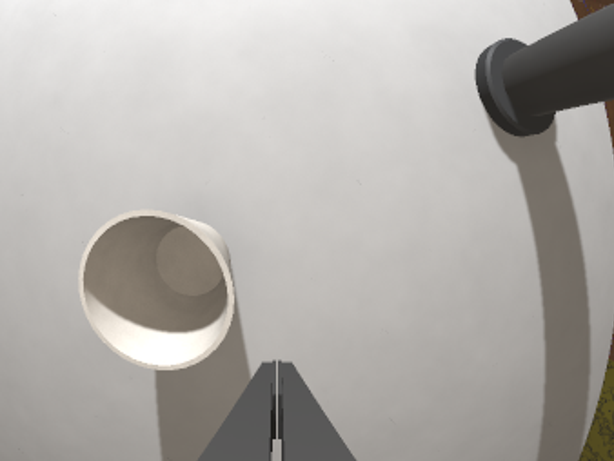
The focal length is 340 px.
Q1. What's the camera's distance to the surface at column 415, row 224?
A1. Its depth is about 25.8cm.

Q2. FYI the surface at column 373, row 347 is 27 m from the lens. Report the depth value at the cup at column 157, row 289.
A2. 22.4cm, roughly.

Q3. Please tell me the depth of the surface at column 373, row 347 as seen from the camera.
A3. I think there's been a mix-up: it looks like 26.6cm, not 27 m.

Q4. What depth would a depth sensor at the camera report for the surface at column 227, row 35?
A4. Roughly 22.7cm.

